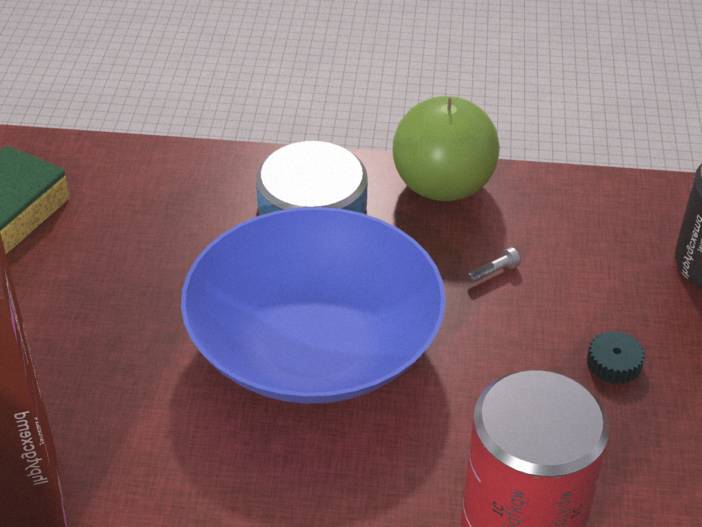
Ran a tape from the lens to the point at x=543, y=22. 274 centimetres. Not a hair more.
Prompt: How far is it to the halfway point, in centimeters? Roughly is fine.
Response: That comes to 137 centimetres.

